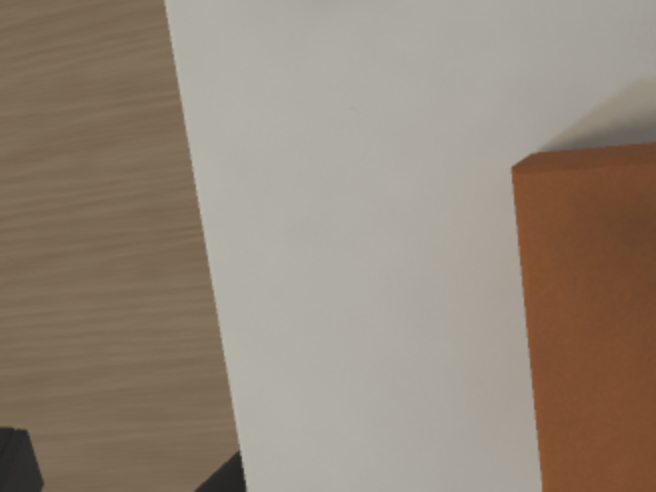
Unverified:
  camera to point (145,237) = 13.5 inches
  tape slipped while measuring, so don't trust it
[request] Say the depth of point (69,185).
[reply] Approximately 44.7 inches.
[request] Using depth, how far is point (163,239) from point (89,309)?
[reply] Approximately 5.2 inches.
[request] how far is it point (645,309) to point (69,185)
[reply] Approximately 40.8 inches.
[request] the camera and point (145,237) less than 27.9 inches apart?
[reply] No.
